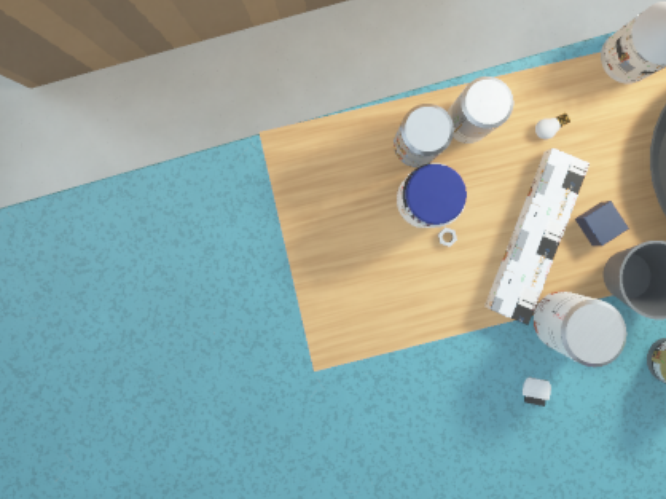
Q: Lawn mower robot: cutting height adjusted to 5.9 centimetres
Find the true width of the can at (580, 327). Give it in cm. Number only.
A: 6.1
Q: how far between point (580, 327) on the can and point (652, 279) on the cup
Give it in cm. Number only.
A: 17
